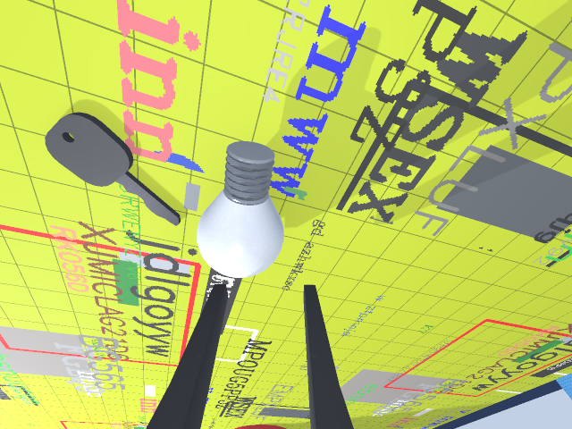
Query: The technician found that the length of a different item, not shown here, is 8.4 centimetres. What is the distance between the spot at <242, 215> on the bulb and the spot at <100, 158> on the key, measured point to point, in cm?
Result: It's about 6.5 cm.
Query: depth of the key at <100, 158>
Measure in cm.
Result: It's about 9.7 cm away.
